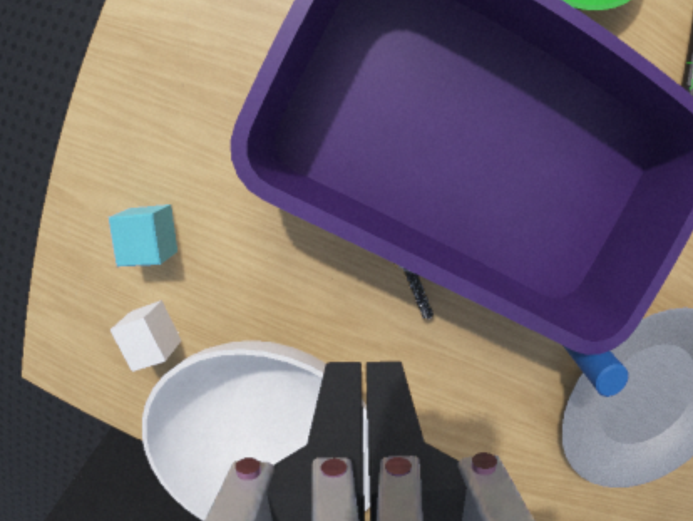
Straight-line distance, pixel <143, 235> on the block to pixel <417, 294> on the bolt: 0.169 m.
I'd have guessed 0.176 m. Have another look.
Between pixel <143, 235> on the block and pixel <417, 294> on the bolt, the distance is 0.169 m.
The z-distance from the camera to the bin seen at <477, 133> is 0.277 m.
